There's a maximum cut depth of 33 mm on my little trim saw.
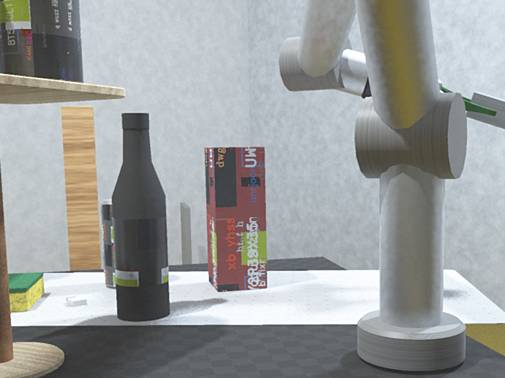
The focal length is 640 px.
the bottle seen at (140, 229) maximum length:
230 mm
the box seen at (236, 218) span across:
81 mm
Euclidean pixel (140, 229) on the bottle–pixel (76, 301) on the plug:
157 mm
